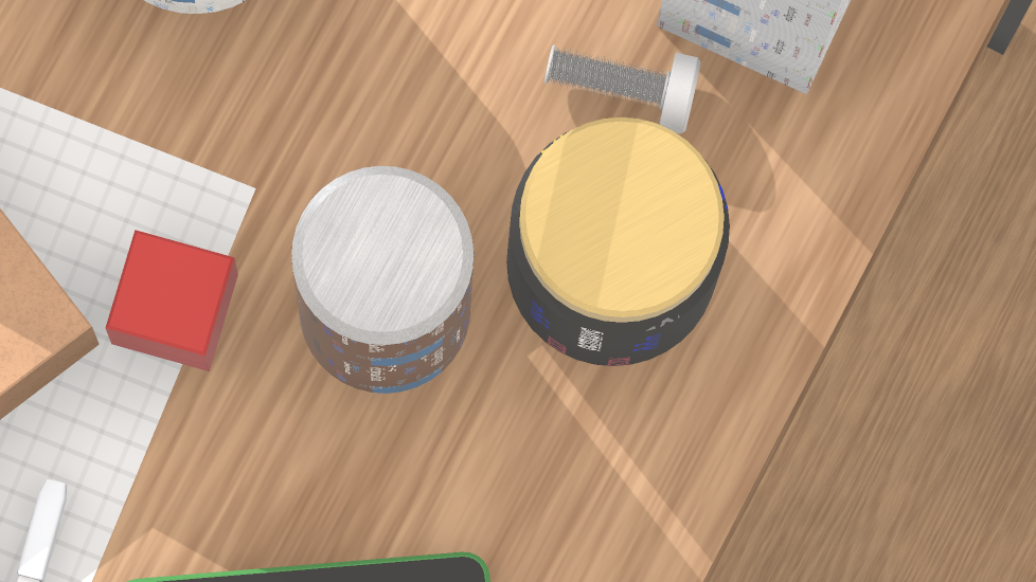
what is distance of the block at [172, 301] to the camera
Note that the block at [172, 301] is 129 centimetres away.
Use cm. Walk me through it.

Distance from the camera: about 129.0 cm (your figure)
No estimate is needed, so the answer is 129.0 cm.
